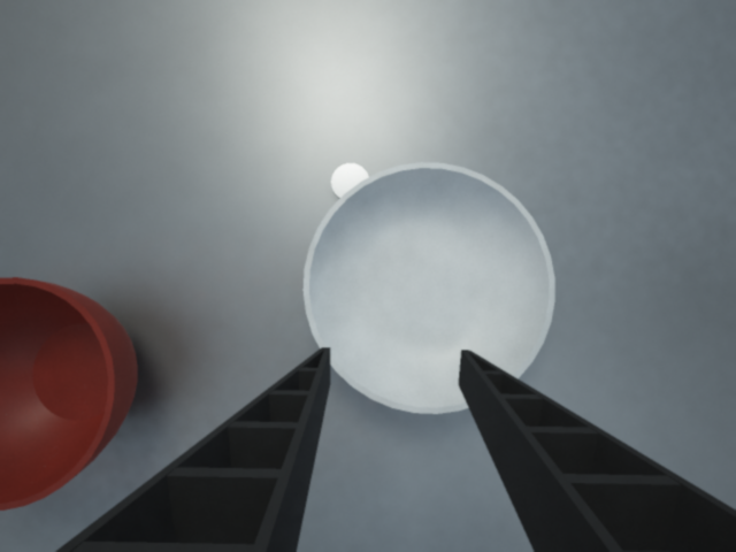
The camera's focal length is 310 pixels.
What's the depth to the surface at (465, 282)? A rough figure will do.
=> 0.18 m
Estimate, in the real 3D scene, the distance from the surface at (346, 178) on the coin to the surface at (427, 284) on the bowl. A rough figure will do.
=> 0.08 m
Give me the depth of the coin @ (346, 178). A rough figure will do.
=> 0.19 m
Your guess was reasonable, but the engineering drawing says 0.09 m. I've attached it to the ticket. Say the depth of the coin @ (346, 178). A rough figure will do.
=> 0.09 m
